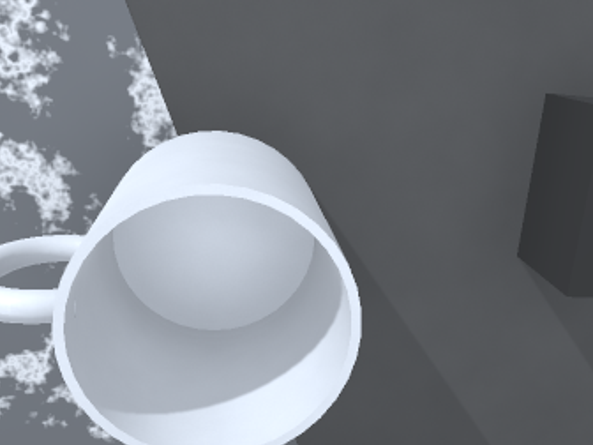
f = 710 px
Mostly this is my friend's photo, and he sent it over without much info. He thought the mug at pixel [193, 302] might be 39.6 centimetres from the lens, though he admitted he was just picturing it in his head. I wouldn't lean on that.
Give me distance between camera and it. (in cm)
29.8 centimetres

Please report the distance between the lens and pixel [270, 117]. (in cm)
28.4 centimetres

